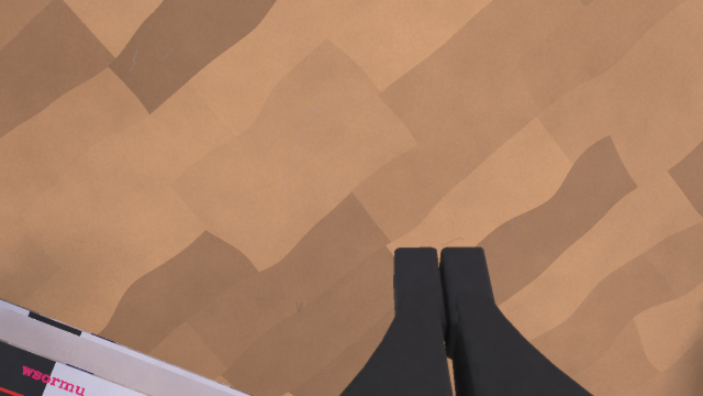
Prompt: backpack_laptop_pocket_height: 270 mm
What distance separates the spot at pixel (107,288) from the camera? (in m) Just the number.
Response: 0.188

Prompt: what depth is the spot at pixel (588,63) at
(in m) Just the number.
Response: 0.184

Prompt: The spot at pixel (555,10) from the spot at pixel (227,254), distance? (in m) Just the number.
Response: 0.128

